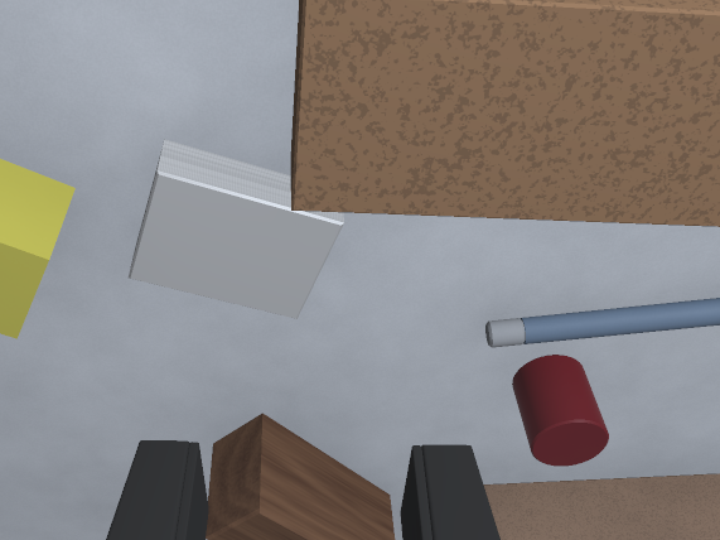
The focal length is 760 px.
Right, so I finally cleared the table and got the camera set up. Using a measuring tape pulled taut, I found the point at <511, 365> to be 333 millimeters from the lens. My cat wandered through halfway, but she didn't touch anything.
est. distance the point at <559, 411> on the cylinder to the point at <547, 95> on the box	145 millimeters.
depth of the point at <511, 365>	333 millimeters.
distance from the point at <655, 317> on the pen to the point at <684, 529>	131 millimeters.
